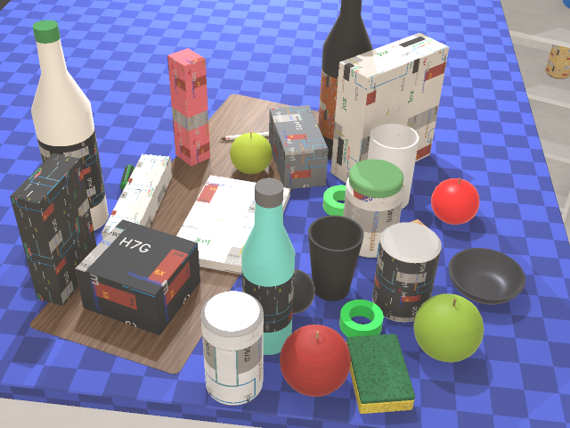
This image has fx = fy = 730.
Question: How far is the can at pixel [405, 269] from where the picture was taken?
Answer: 34.2in

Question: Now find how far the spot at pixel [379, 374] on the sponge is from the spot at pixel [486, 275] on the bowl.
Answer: 9.9in

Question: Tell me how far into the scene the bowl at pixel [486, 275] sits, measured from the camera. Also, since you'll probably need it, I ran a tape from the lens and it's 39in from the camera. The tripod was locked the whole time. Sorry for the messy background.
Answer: 39in

